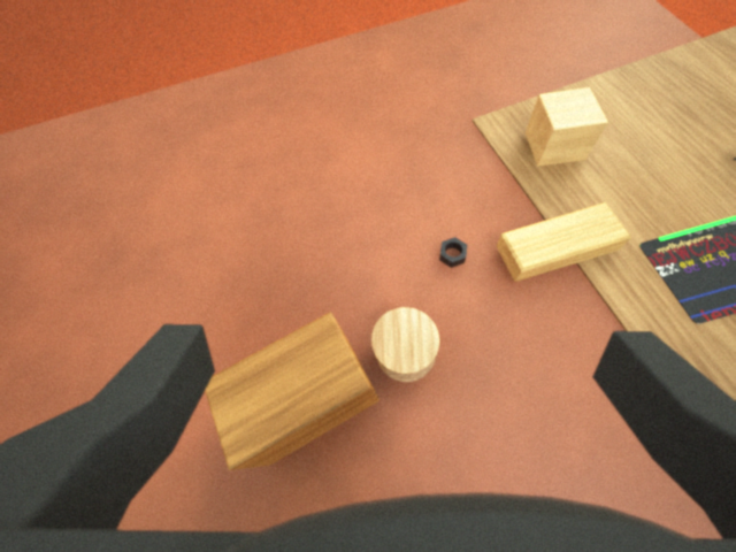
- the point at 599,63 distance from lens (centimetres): 29.2
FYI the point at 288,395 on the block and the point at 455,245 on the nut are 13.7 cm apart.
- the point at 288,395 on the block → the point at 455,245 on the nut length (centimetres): 13.7
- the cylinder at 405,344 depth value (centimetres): 18.2
